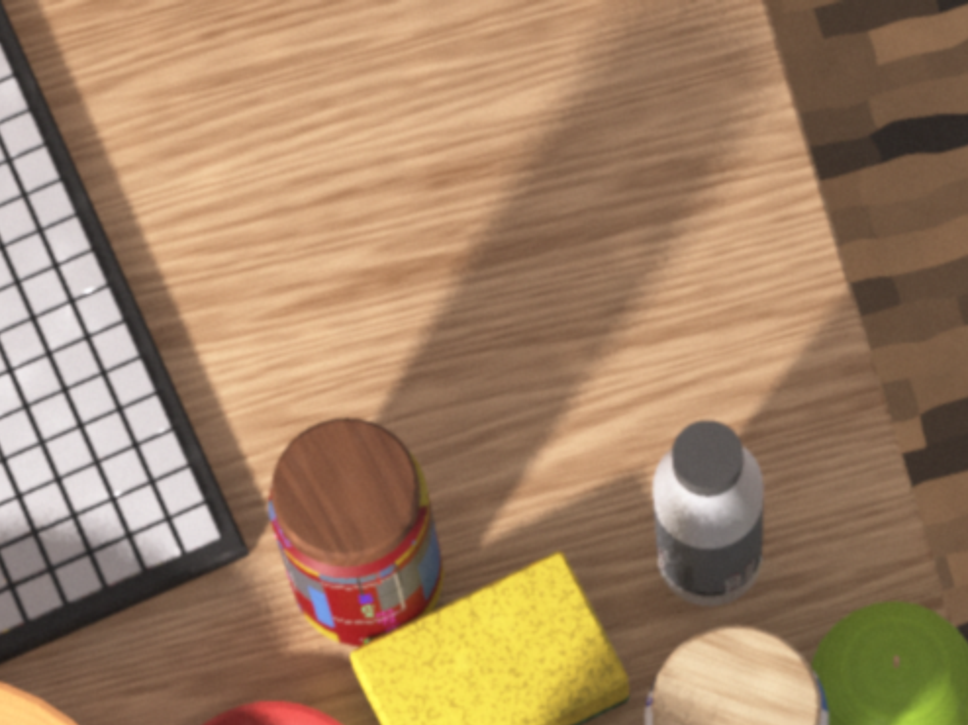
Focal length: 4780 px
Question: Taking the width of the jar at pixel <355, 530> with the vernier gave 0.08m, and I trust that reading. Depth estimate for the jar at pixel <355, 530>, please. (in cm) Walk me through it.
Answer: Real size = 8.0 cm (your figure)
Opposite edges: (280, 553), (430, 505)
Apparent size = sqrt((430 - 280)^2 + (553 - 505)^2) = 157 px
Distance = focal length * real size / apparent size = 4780 * 8.0 / 157 = 243.6 cm
